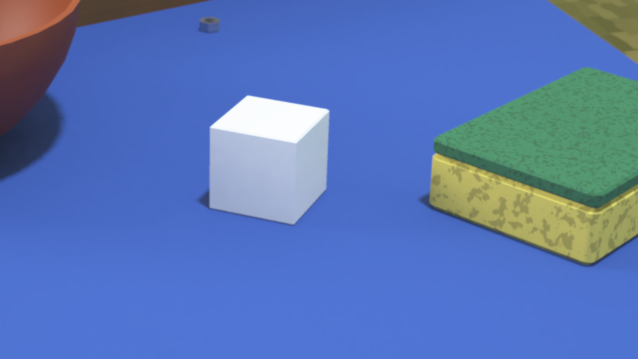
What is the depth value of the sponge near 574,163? 54cm.
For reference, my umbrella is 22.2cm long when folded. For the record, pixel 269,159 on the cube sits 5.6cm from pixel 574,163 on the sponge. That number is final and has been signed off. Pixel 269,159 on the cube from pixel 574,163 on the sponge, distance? 5.6cm.
